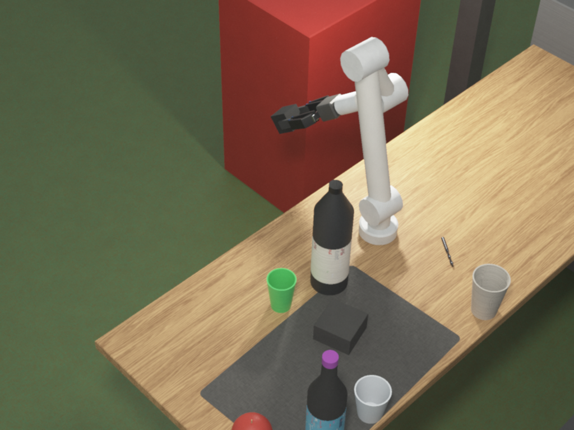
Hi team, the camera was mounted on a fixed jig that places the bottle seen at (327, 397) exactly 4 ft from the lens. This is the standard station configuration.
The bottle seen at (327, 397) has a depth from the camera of 4 ft.
